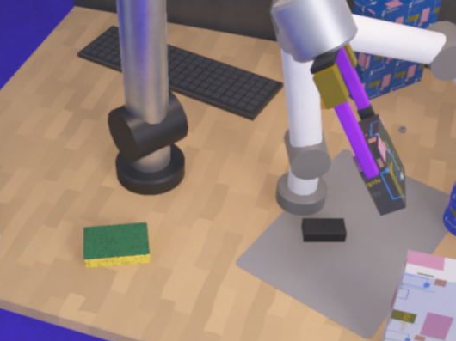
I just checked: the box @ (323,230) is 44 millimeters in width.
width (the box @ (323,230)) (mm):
44
